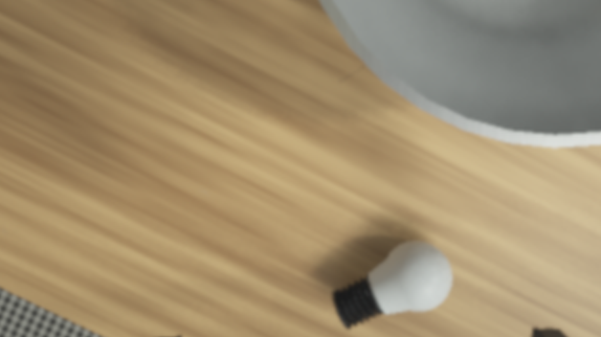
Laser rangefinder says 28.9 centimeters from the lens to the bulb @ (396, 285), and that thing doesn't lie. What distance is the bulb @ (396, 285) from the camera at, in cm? 28.9
